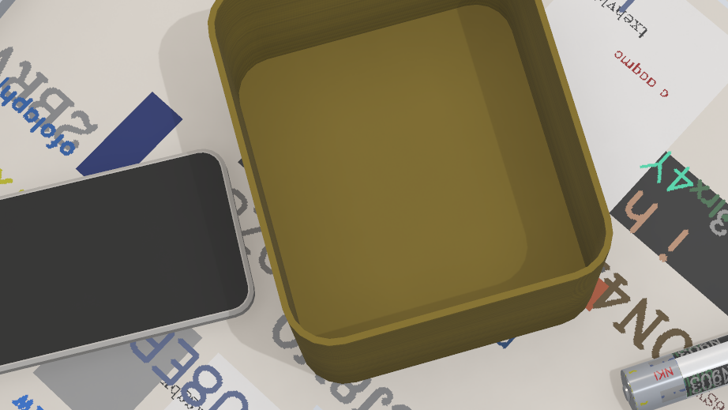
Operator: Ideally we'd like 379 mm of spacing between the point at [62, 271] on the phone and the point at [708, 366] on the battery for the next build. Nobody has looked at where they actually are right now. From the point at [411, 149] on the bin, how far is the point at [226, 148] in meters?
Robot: 0.074 meters
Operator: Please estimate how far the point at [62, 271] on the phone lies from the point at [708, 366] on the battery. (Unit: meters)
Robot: 0.251 meters
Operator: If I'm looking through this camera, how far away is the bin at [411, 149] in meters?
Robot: 0.717 meters
